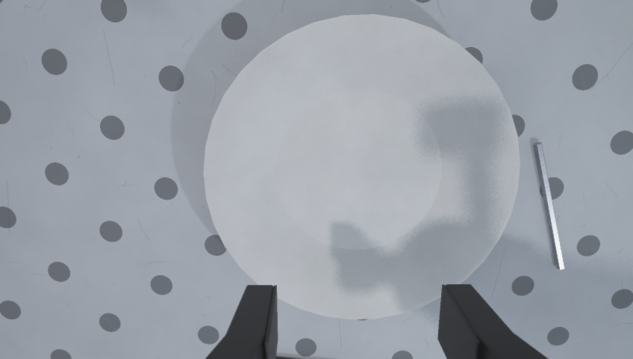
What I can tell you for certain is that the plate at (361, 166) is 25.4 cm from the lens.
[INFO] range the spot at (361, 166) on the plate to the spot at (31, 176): 19.3 cm
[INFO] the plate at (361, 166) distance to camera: 25.4 cm
